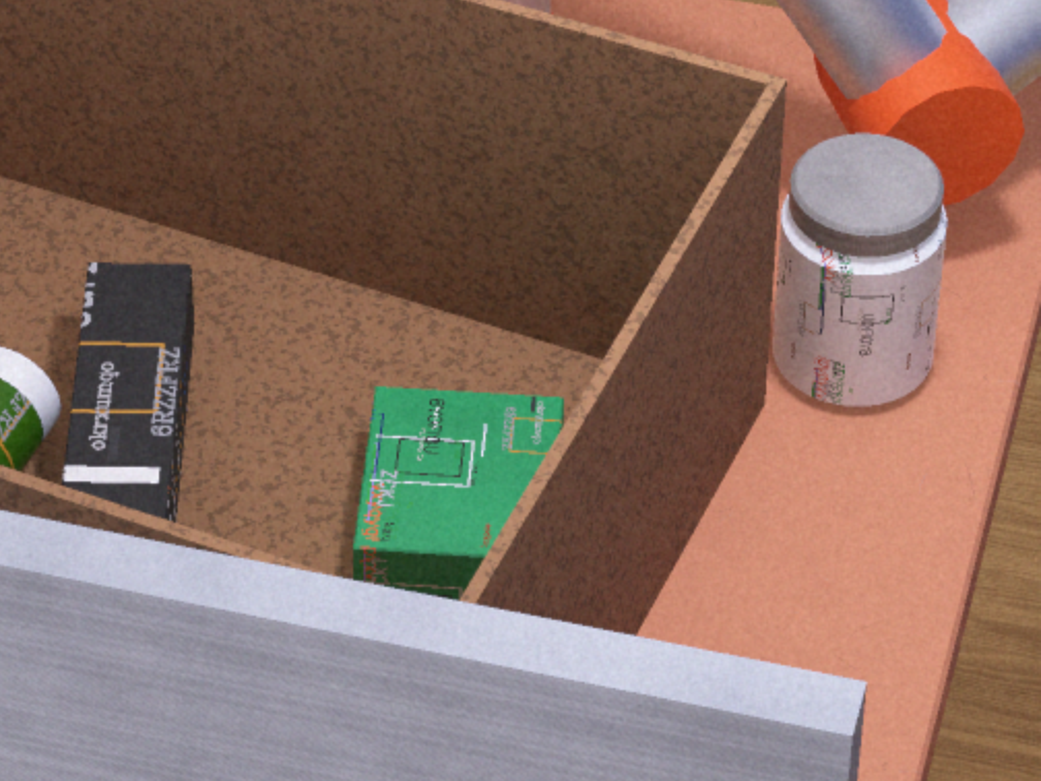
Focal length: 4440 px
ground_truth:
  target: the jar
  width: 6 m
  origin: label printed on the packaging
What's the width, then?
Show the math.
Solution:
6 m can't be right, so I'll go by the picture.
Depth ≈ 172.1 cm
Opposite edges: (779, 264), (940, 276)
Size in the image = sqrt((940 - 779)^2 + (276 - 264)^2) = 161 px
Real size = depth * size in the image / focal length = 172.1 * 161 / 4440 = 6.2 cm
